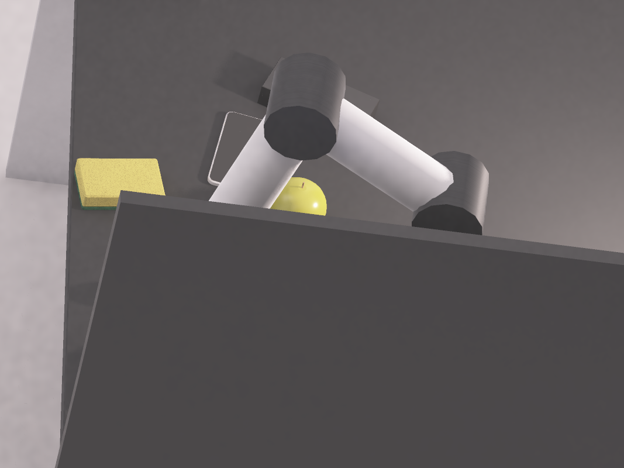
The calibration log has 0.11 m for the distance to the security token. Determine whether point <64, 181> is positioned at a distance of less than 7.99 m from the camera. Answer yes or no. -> Yes
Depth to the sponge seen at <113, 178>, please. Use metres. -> 4.51 m
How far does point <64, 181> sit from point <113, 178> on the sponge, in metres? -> 1.12 m
